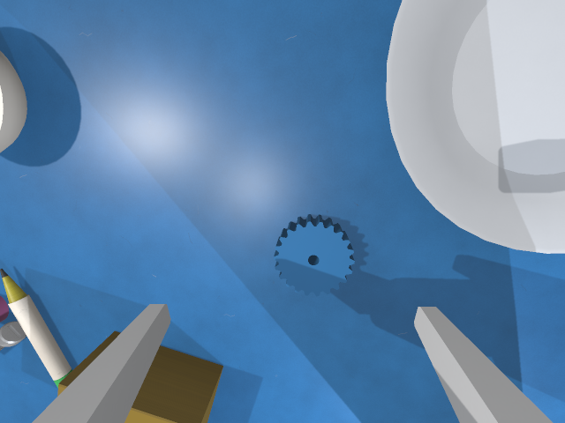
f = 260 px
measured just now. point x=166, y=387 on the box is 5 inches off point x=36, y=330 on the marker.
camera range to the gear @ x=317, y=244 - 6.7 inches
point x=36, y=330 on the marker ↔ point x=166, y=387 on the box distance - 5 inches
